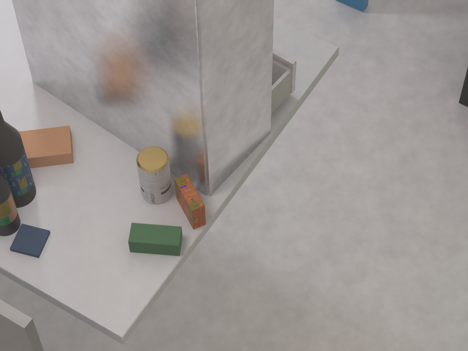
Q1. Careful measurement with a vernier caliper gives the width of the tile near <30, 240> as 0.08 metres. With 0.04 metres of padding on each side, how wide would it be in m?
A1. 0.16 metres

